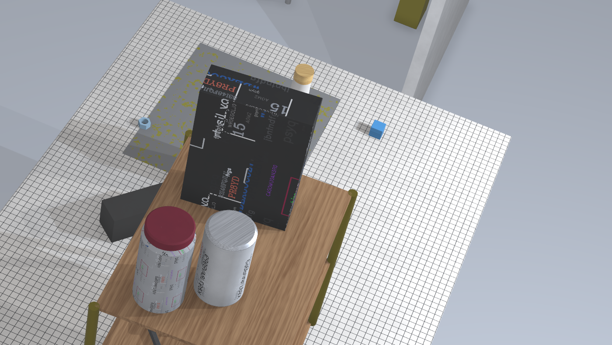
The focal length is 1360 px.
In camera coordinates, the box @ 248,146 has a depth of 1.8 m.
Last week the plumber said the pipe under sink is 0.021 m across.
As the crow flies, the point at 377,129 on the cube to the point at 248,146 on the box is 0.7 m.
